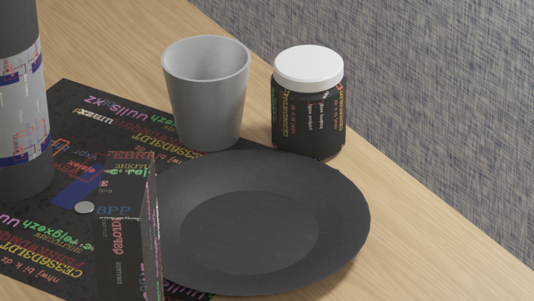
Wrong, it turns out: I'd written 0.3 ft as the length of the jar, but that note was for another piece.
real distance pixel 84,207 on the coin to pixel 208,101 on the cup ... 0.5 ft.
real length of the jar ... 0.4 ft.
